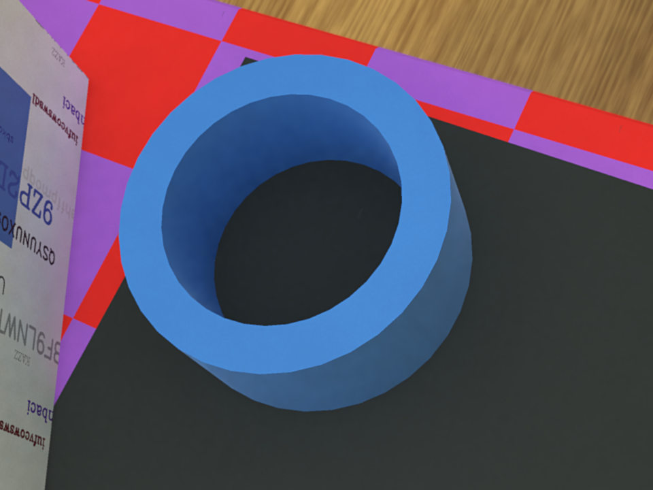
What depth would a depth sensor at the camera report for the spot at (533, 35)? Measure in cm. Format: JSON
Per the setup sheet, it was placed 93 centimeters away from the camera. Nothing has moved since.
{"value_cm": 93}
